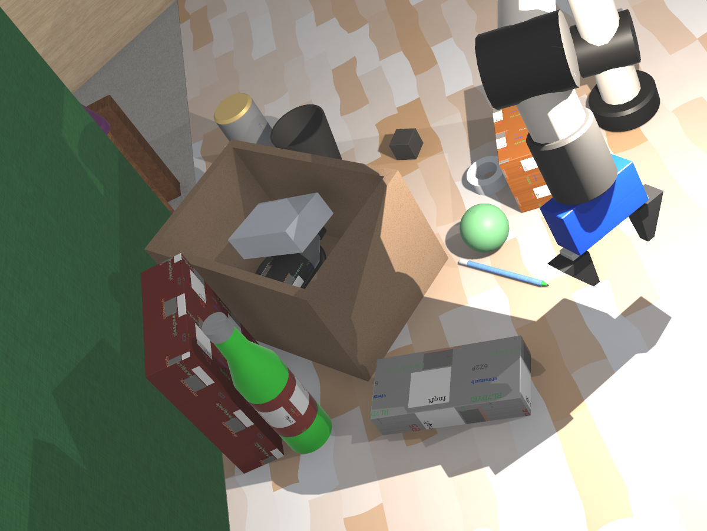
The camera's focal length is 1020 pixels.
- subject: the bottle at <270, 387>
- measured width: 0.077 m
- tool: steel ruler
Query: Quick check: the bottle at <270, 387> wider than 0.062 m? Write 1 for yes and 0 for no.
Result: 1
